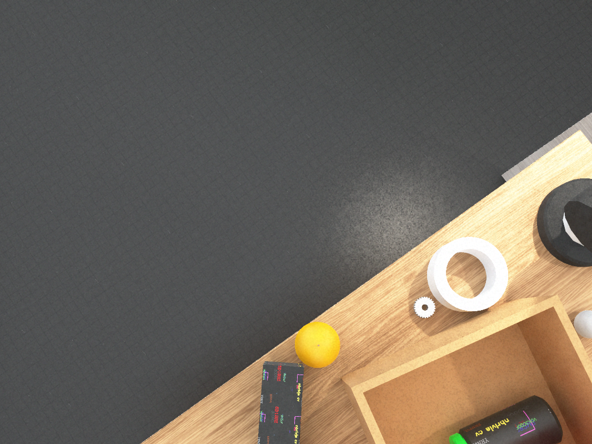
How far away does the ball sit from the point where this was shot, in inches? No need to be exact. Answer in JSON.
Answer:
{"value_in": 39}
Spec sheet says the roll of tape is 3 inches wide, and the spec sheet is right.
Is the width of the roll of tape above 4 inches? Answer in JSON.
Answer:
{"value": false}
